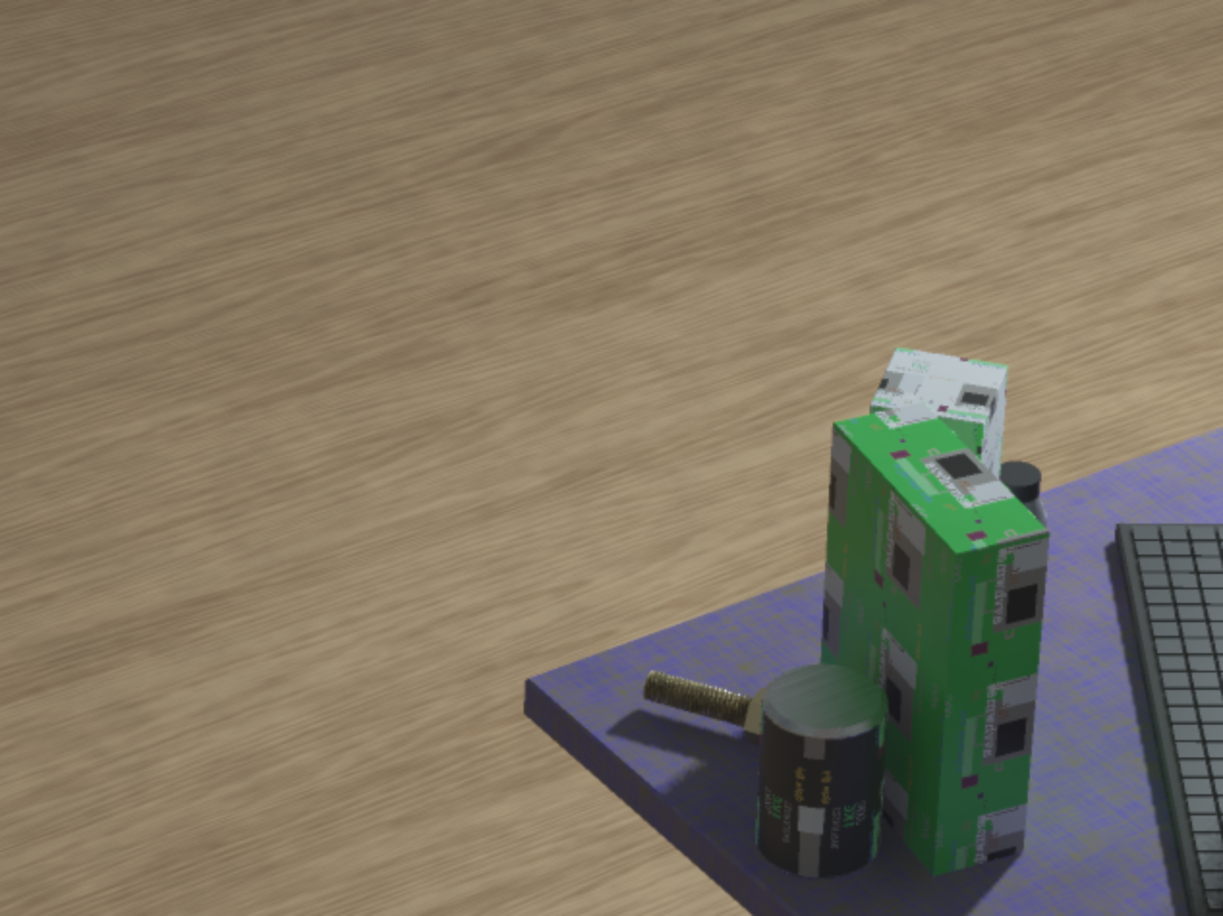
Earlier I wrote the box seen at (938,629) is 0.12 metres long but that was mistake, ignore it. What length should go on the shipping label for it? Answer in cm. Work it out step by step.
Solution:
Depth ≈ 274.3 cm
Endpoints: (921, 860), (943, 424)
Size in pixels = √((943 − 921)² + (860 − 424)²) = 437 px
Focal length ≈ 4630 px
Physical size = depth × size in pixels / focal length = 274.3 × 437 / 4630 = 25.9 cm
